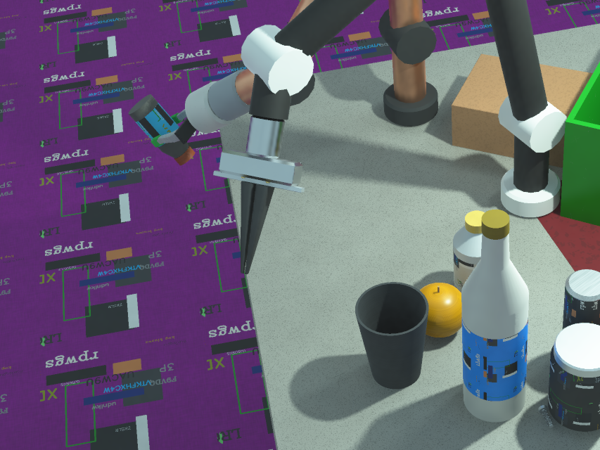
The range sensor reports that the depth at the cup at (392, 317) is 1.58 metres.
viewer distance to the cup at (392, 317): 1.58 metres
